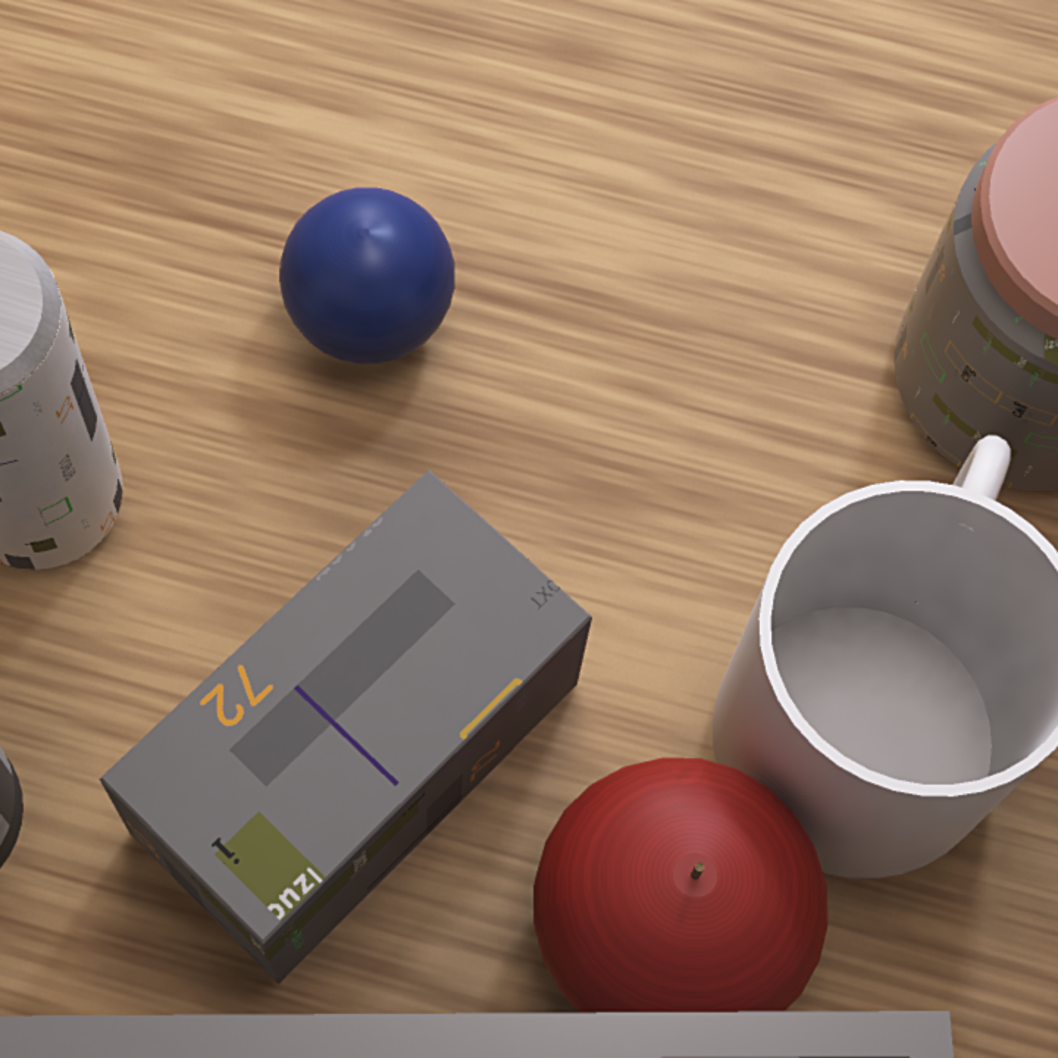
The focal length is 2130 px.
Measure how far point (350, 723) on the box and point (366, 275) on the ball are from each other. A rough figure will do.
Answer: That's roughly 15cm.
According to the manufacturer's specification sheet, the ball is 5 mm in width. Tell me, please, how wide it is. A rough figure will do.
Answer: I think there's been a mix-up: it looks like 5cm, not 5 mm.
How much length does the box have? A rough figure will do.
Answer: It's 13cm long.
